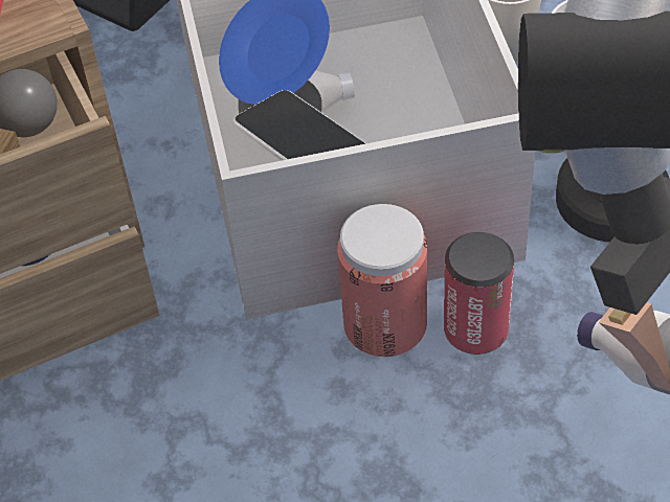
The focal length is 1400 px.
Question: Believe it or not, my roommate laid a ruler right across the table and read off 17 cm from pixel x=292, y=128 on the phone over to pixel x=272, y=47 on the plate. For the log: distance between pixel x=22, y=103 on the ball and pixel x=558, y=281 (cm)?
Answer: 65 cm

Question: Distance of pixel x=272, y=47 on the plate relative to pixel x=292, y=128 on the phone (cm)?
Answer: 17 cm

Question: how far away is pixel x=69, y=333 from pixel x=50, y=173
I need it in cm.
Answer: 25 cm

